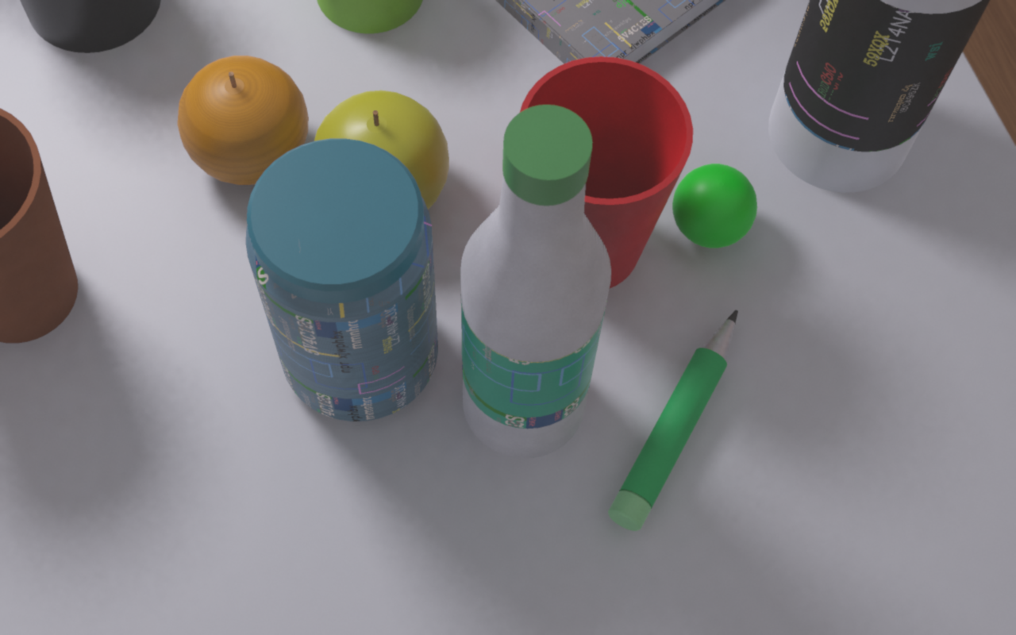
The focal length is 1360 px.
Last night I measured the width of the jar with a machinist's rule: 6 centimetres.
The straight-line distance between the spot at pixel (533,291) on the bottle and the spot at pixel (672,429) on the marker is 12.9 centimetres.
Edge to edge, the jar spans 6 centimetres.
